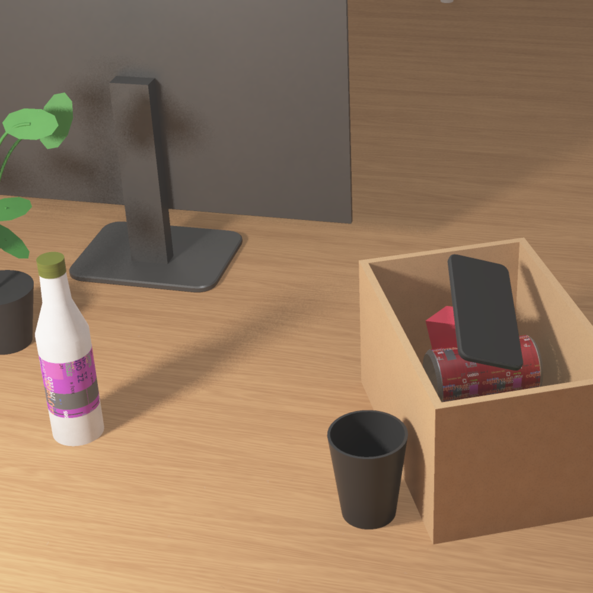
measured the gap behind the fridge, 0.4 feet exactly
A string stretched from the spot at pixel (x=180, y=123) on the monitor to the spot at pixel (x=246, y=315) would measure 0.9 feet.
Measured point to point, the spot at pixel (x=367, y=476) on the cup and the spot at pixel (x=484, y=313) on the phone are 0.8 feet apart.
